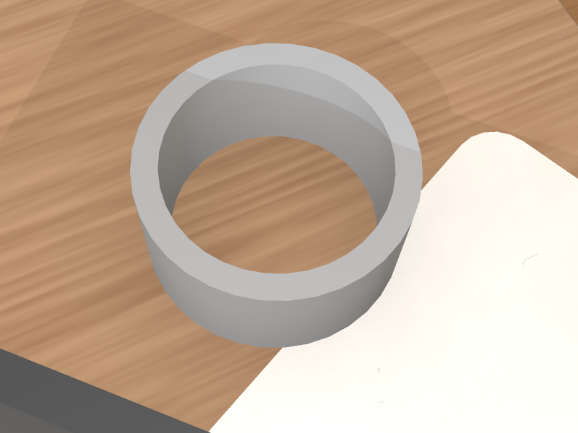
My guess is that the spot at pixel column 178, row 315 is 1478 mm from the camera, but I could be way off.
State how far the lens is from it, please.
about 312 mm
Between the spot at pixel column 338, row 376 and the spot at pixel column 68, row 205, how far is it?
about 117 mm
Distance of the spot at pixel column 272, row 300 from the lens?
about 265 mm
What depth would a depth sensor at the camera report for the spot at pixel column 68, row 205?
about 329 mm
